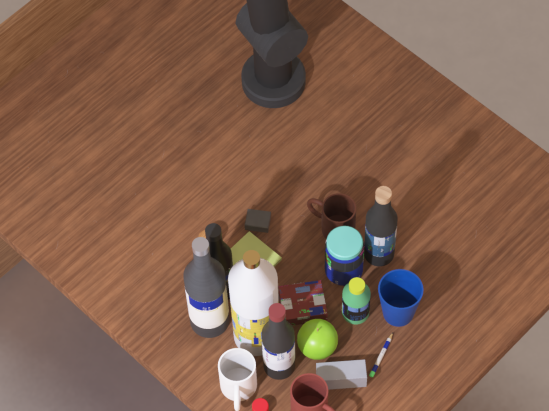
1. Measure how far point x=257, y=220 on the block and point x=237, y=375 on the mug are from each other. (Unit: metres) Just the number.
0.33
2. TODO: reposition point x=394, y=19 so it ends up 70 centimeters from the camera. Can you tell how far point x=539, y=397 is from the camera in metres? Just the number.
3.71
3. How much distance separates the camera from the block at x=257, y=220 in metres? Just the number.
3.18
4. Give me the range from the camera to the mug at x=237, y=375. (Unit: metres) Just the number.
3.04
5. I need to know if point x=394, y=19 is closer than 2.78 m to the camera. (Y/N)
N
